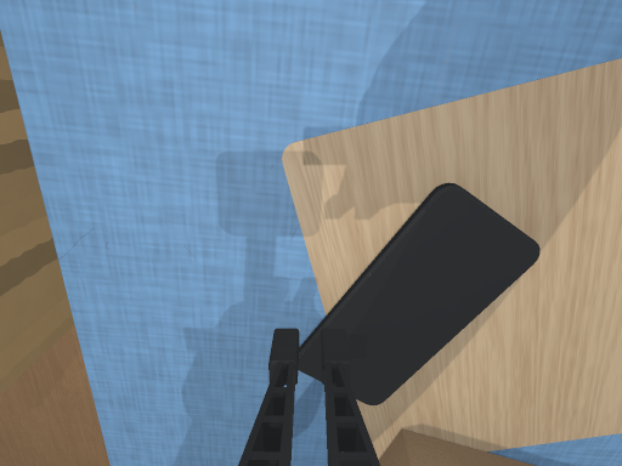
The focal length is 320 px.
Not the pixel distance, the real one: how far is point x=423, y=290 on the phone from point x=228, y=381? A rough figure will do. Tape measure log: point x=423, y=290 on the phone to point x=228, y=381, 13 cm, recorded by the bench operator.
13 cm.
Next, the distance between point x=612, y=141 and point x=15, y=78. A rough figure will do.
25 cm.
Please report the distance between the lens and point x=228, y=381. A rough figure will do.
20 cm.
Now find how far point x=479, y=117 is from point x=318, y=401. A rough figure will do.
18 cm.
